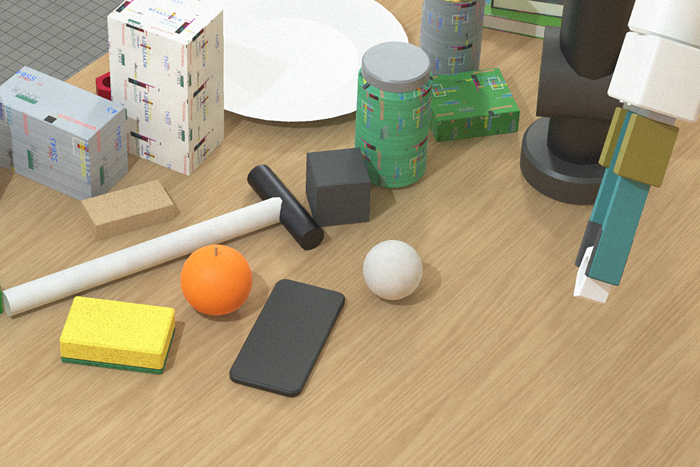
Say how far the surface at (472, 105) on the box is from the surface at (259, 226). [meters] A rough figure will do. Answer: 0.3
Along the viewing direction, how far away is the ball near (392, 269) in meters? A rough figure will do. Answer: 2
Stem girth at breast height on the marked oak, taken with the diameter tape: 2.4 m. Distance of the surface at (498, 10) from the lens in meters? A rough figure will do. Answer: 2.4
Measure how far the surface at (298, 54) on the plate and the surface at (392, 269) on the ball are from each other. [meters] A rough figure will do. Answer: 0.4
